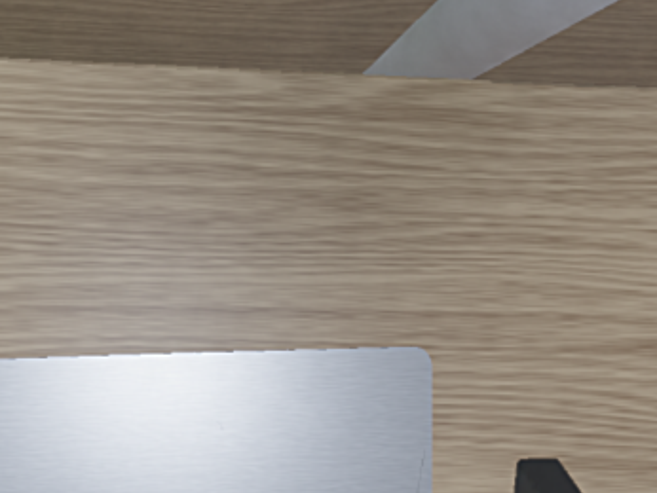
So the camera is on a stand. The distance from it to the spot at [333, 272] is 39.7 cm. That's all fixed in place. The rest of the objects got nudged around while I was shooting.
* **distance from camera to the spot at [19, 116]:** 36.5 cm.
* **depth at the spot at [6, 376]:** 36.9 cm.
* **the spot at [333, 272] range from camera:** 39.7 cm.
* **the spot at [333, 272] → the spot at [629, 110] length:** 19.6 cm.
